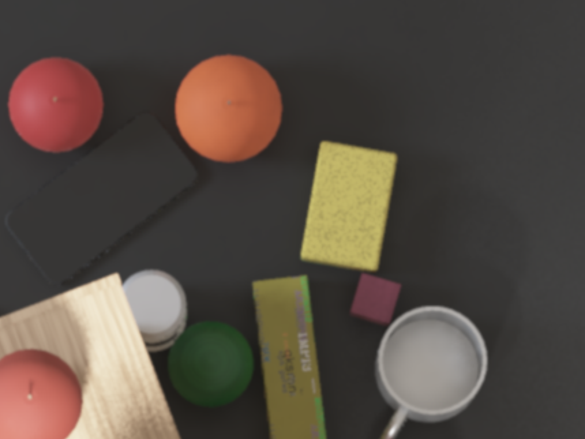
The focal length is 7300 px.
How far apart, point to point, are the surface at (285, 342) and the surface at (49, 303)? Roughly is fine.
approximately 0.6 m
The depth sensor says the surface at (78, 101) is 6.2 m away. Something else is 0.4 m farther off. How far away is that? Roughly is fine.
6.6 m
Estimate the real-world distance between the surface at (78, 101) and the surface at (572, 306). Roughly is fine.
approximately 0.5 m
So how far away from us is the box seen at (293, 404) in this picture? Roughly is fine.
approximately 6.2 m
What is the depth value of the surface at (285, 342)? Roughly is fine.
approximately 6.2 m
